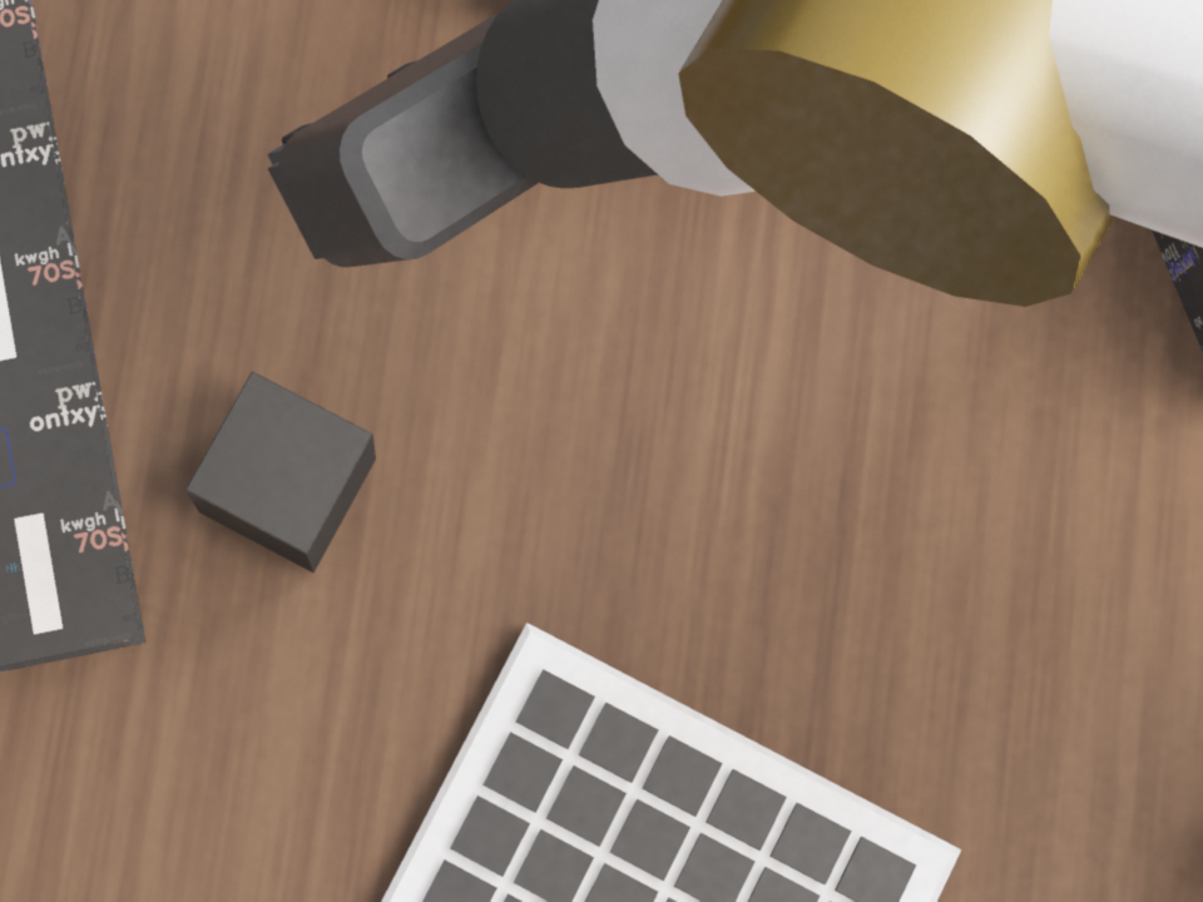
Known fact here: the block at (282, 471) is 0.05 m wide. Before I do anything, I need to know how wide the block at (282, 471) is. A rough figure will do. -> 0.05 m.
